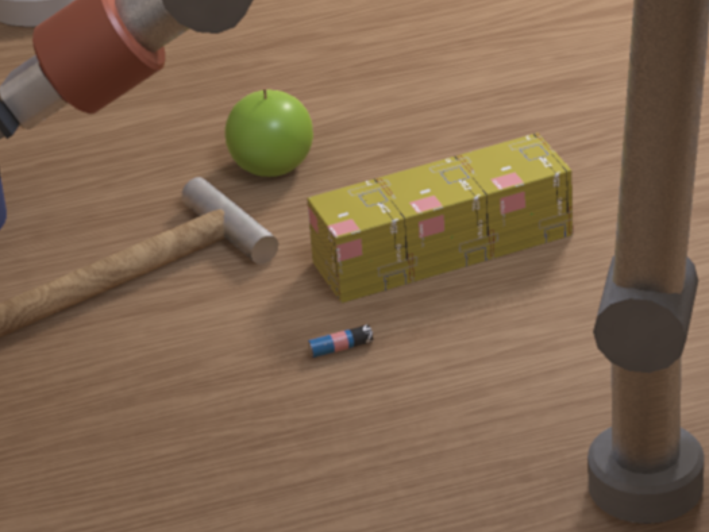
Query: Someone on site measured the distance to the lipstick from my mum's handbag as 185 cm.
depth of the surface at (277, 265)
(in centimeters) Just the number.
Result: 213
